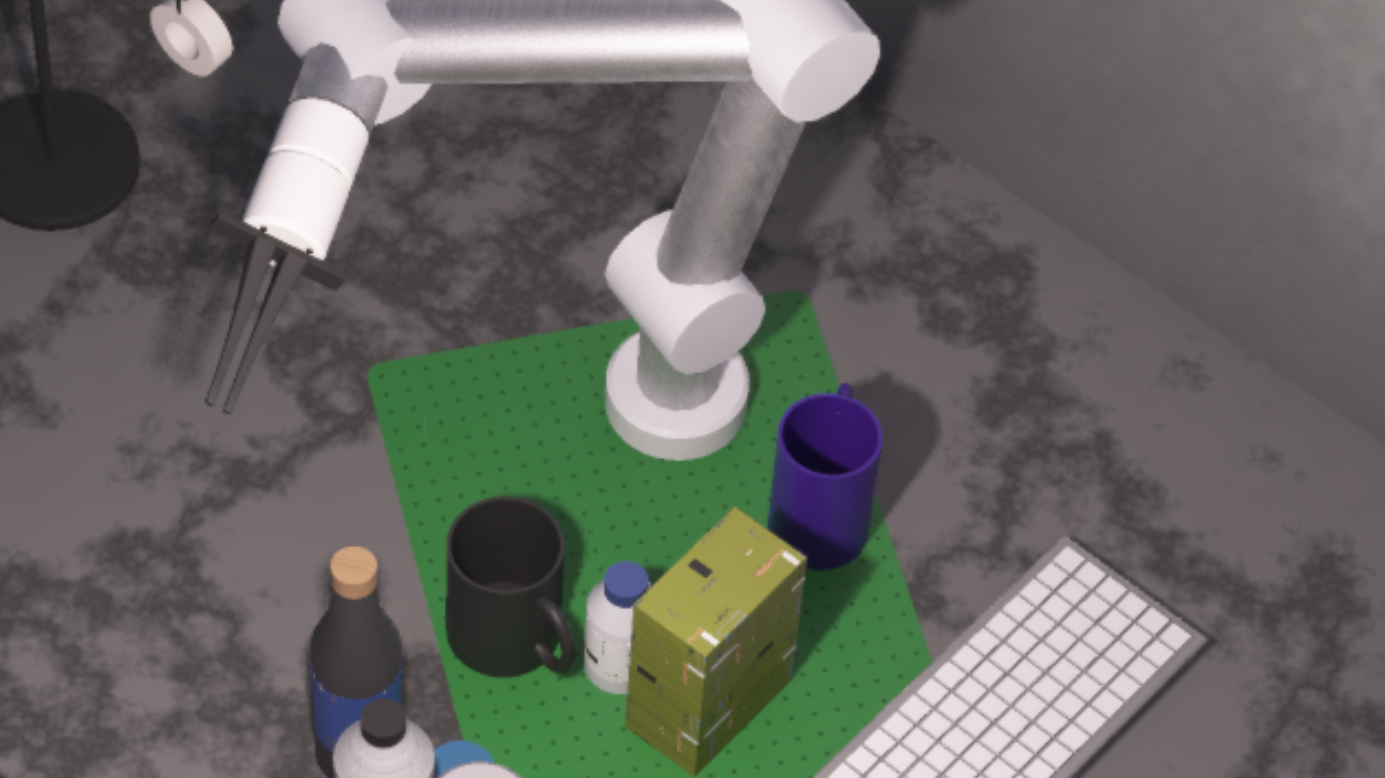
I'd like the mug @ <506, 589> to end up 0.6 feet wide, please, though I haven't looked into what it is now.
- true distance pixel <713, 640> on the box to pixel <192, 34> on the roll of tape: 1.9 feet
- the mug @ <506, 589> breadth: 0.3 feet
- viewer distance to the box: 9.6 feet
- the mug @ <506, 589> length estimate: 0.4 feet
